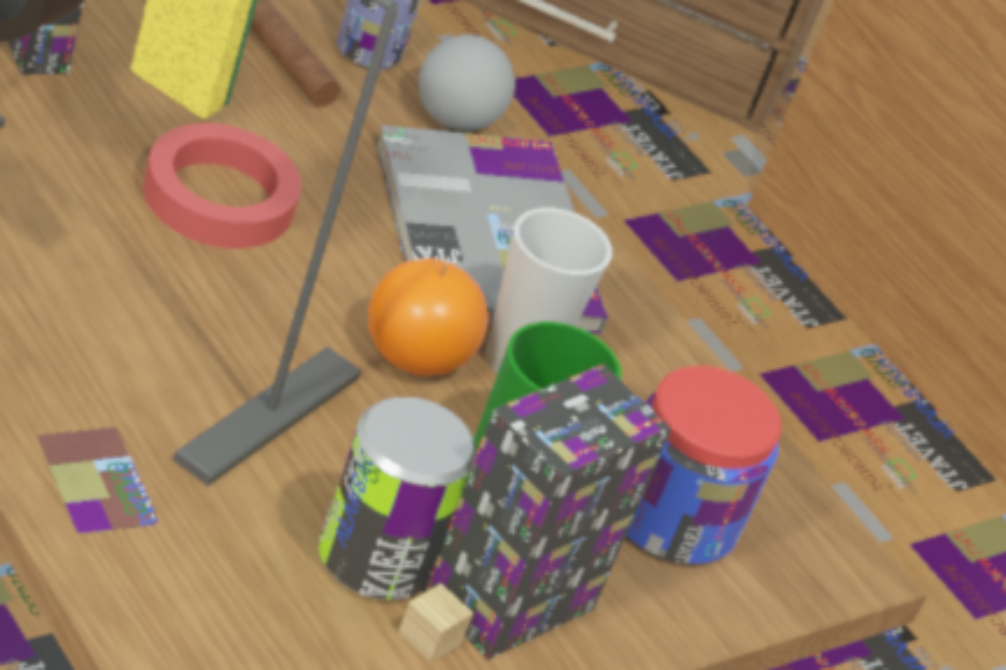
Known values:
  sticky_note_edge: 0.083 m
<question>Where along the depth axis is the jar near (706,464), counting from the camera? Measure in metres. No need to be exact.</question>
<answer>1.8</answer>
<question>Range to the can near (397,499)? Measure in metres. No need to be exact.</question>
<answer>1.7</answer>
